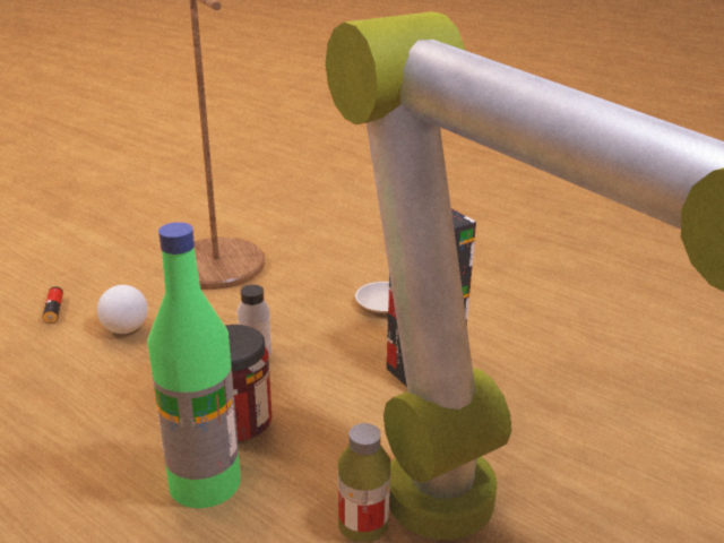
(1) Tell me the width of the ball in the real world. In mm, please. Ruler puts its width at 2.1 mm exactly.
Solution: Roughly 64 mm. The 2.1 mm figure must have the wrong number or unit.
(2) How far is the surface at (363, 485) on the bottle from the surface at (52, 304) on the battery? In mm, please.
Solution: 600 mm
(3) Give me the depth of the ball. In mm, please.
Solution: 1047 mm
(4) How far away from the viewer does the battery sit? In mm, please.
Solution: 1111 mm
